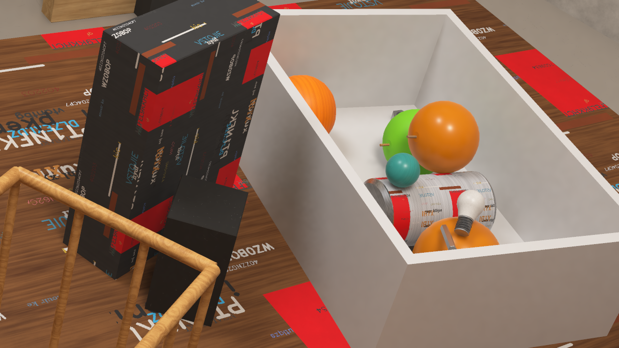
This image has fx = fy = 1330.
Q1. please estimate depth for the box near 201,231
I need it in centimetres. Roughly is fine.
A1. 105 cm, roughly.

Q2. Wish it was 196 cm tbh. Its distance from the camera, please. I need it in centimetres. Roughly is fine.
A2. 105 cm, roughly.

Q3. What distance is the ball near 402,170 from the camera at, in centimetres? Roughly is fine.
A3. Its depth is about 120 cm.

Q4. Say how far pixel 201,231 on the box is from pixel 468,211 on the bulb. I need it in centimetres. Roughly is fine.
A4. Roughly 24 cm in a straight line.

